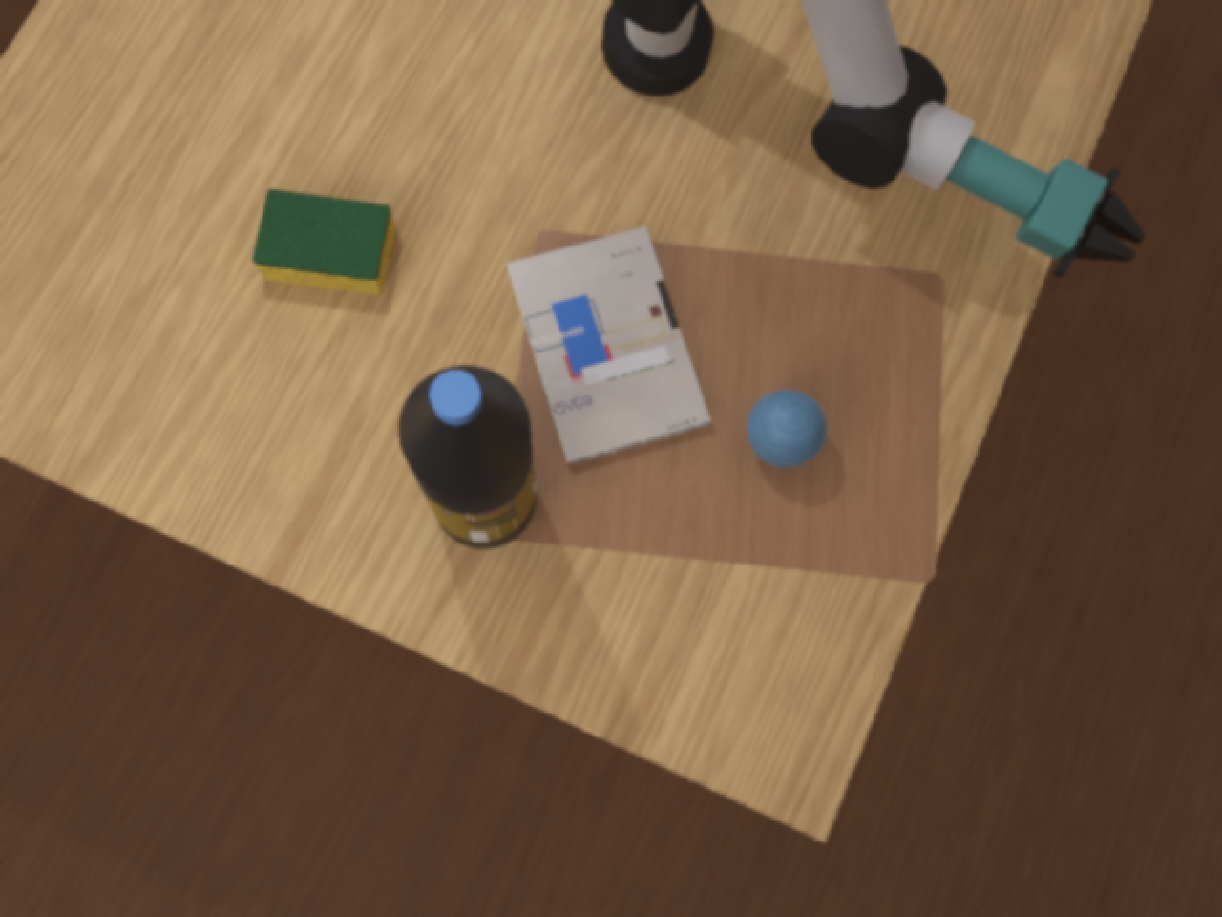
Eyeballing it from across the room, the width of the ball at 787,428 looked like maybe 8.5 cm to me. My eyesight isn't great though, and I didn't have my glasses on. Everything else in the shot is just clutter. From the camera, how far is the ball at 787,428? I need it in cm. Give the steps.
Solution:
Real span ~ 6.4 cm
Edges: (747, 428), (825, 428)
Span in pixels = 825 - 747 = 78 px
Focal length ~ 1180 px
Depth = focal length * real span / span in pixels = 1180 * 6.4 / 78 = 96.8 cm
